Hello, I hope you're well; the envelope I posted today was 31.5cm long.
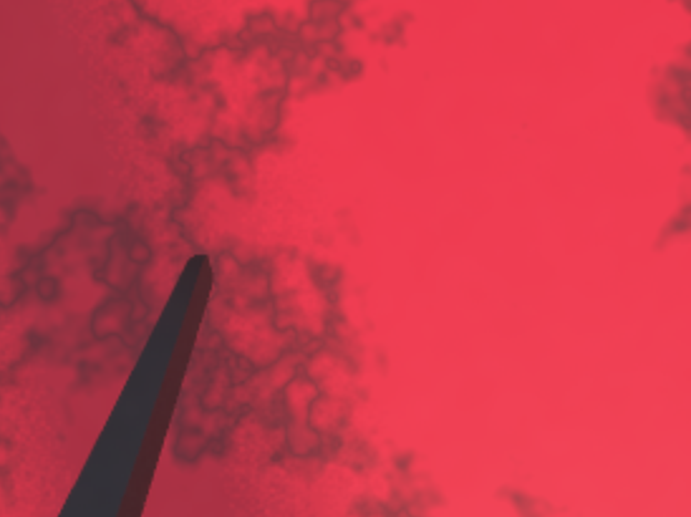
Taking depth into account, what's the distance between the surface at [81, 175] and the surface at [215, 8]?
Around 5.5cm, point to point.
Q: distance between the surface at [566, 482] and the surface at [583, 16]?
The distance is about 12cm.
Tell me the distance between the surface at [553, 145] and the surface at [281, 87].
Approximately 7.2cm.
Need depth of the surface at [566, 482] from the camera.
Estimated at 22.5cm.
